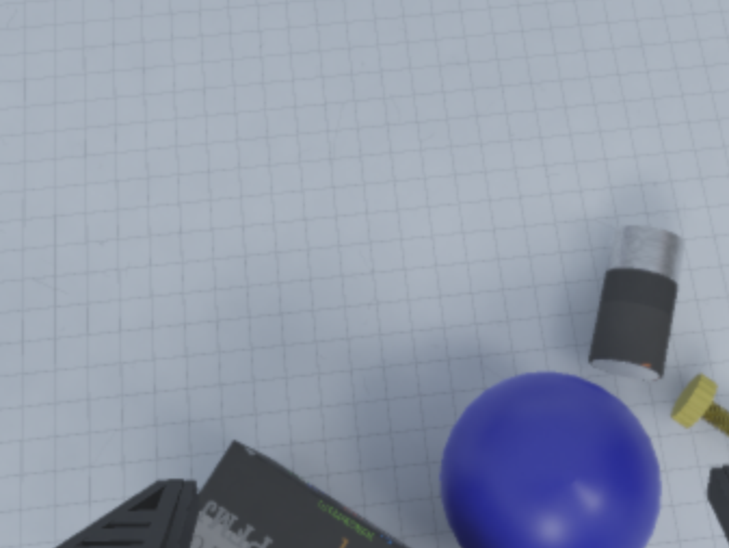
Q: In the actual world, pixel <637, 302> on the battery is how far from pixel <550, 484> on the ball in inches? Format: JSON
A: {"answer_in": 3.4}
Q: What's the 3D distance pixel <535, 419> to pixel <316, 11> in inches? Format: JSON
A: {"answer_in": 7.8}
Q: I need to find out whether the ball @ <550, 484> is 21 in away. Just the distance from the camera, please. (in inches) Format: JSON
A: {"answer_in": 9.8}
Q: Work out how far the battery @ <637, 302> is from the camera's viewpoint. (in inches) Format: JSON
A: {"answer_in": 12}
